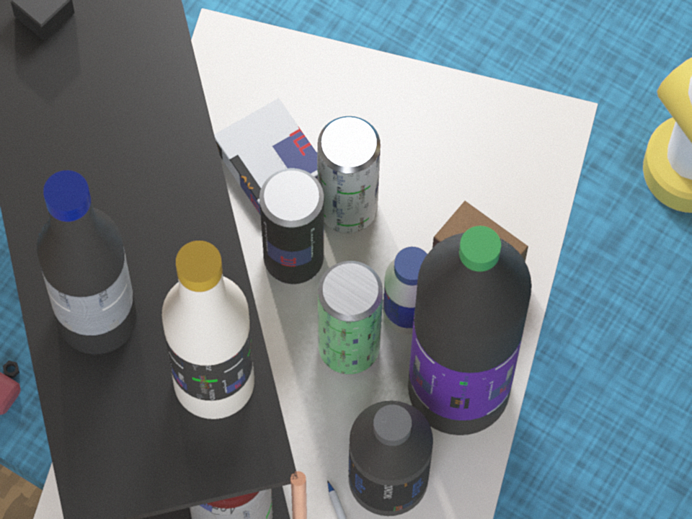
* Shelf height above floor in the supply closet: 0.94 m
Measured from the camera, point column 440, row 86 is 2.15 m away.
